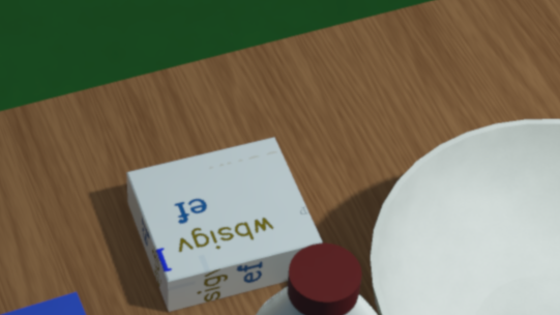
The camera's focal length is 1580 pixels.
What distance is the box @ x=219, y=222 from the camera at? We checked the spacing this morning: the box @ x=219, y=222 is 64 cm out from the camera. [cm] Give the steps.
Distance = 64.0 cm (given)
Answer: 64.0 cm
